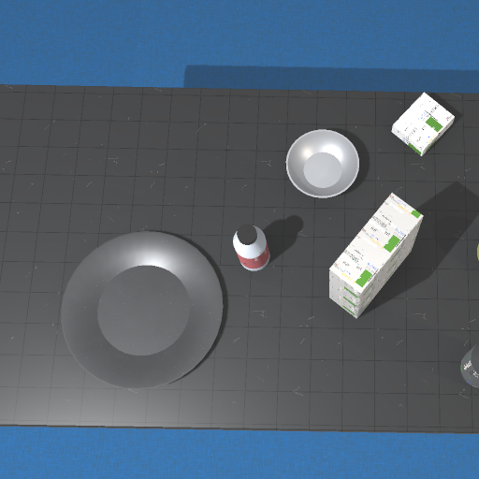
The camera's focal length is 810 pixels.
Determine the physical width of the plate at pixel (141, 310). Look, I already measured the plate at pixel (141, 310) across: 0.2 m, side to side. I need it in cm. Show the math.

True size = 20.0 cm, as given
So the width is 20.0 cm.
